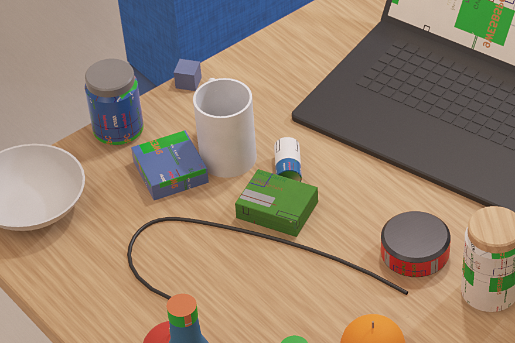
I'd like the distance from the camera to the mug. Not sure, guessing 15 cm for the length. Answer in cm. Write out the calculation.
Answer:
Real size: about 12.7 cm
Edge pixels: (221, 78), (228, 177)
Apparent size = sqrt((228 - 221)^2 + (177 - 78)^2) = 99 px
Focal length: about 1490 px
Depth = focal length * real size / apparent size = 1490 * 12.7 / 99 = 191.1 cm
